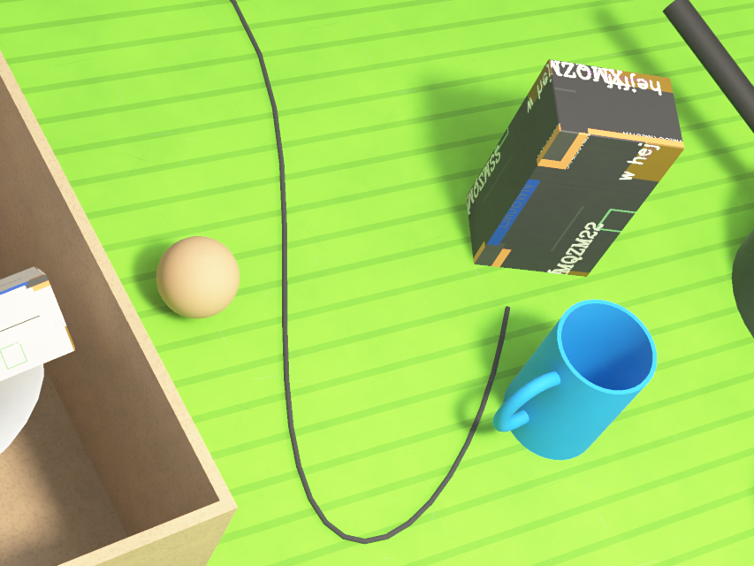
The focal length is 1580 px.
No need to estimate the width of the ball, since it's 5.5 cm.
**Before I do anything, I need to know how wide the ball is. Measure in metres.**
0.055 metres

